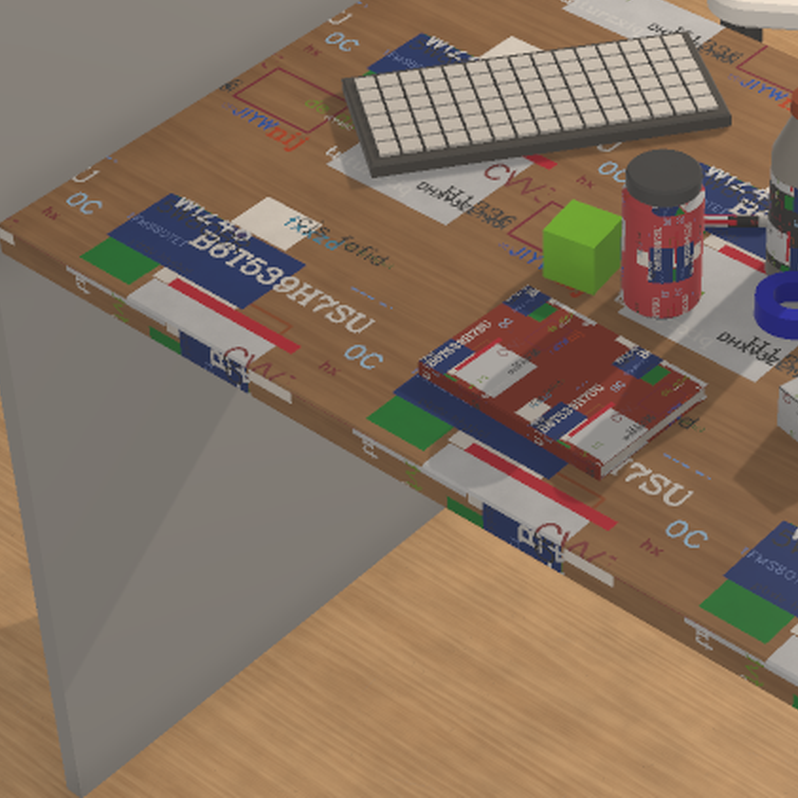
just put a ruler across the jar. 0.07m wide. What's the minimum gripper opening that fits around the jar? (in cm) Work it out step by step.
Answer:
Actual size = 7.0 cm (your figure)
So the width is 7.0 cm.
